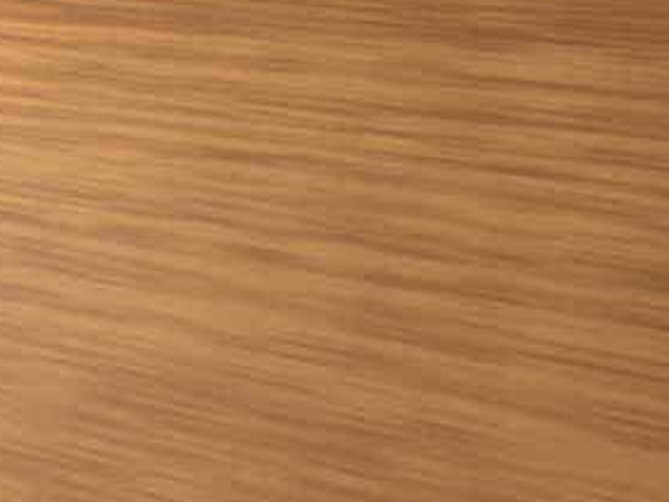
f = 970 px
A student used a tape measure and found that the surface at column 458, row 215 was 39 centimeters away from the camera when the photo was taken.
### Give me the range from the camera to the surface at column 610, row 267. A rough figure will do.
36 centimeters

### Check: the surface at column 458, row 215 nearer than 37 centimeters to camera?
No

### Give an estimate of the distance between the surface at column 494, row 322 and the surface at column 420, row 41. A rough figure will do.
15 centimeters

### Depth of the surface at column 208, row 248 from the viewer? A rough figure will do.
42 centimeters

